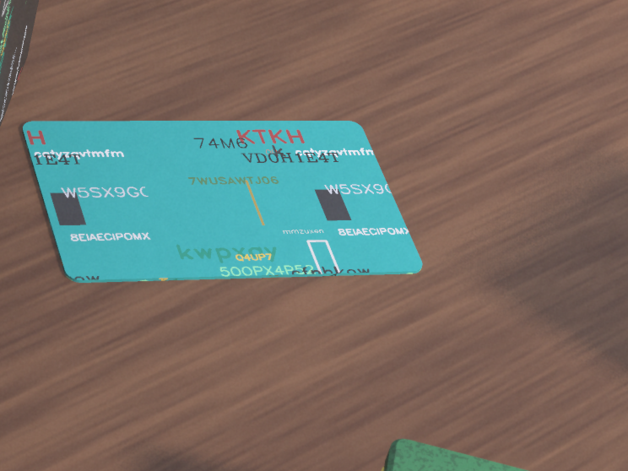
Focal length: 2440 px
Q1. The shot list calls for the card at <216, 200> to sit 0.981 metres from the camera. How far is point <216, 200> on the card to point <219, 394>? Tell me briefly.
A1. Straight-line distance, point <216, 200> on the card to point <219, 394>: 0.063 metres.

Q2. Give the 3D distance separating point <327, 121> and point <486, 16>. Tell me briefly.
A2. From point <327, 121> to point <486, 16> it is 0.074 metres.

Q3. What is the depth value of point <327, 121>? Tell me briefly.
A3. The z-distance from the camera to point <327, 121> is 0.603 metres.

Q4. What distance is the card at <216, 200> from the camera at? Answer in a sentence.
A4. In camera coordinates, the card at <216, 200> has a depth of 0.57 metres.

